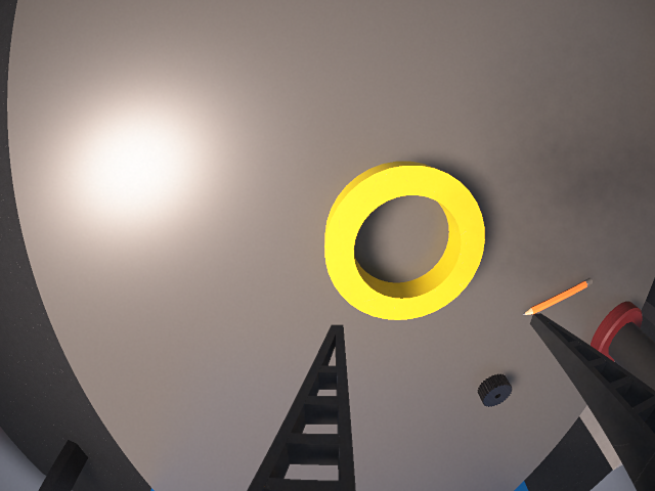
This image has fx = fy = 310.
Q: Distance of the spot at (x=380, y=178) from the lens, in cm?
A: 19cm.
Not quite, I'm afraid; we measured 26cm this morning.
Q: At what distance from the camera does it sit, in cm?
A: 26cm.
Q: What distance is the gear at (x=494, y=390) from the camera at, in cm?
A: 38cm.
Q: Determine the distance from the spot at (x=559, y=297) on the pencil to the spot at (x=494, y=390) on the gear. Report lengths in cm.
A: 16cm.
